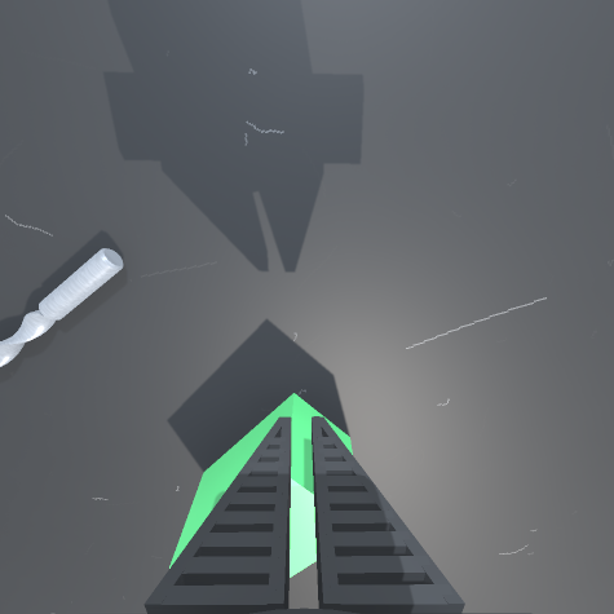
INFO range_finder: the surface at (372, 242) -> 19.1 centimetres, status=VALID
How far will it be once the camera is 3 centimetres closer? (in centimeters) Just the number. 16.1
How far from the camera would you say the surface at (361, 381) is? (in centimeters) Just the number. 22.5
